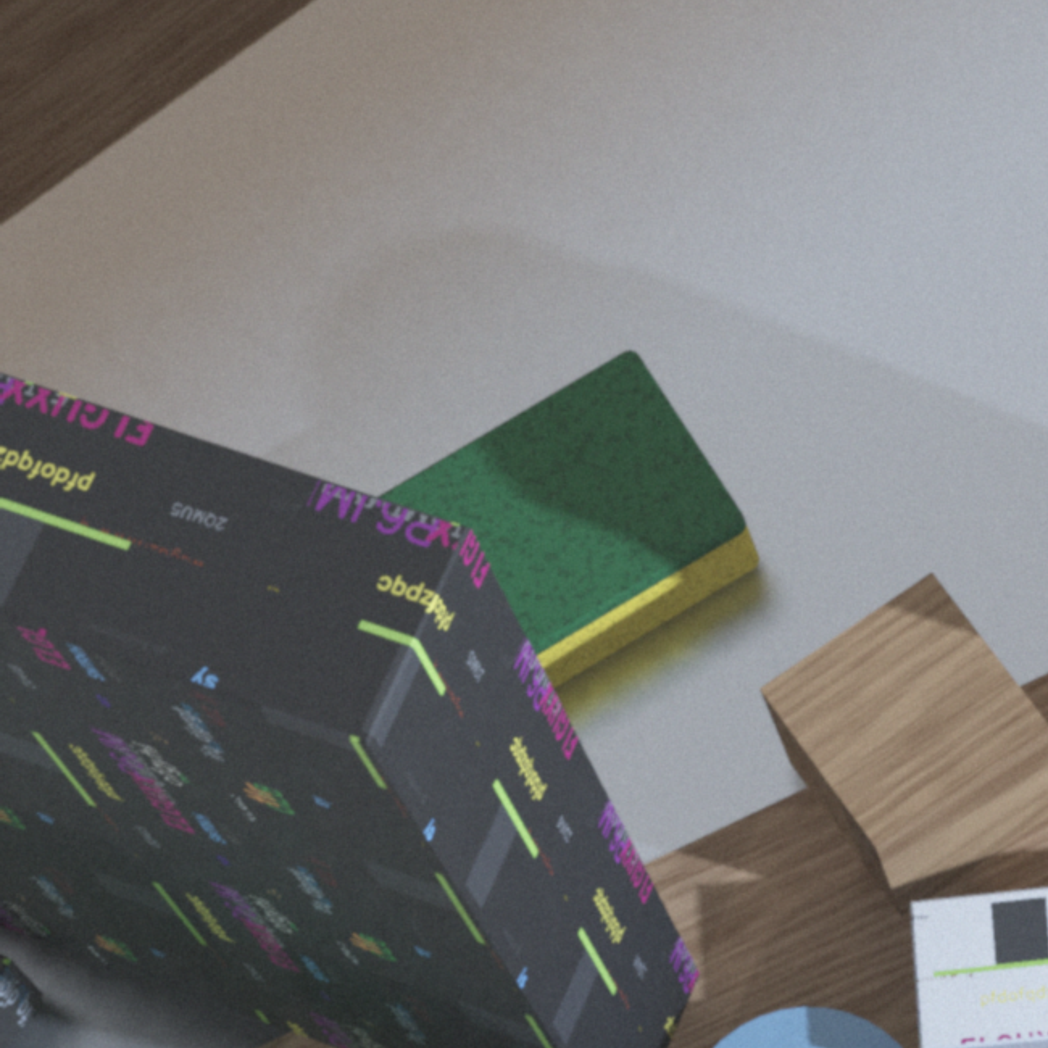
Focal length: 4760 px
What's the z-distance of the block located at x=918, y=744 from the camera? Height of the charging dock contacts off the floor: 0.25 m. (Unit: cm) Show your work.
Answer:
Actual span ≈ 6.0 cm
Opposite edges: (823, 808), (1011, 678)
Span in the image = √((1011 - 823)² + (808 - 678)²) = 229 px
Depth = focal length × actual span / span in the image = 4760 × 6.0 / 229 = 124.7 cm
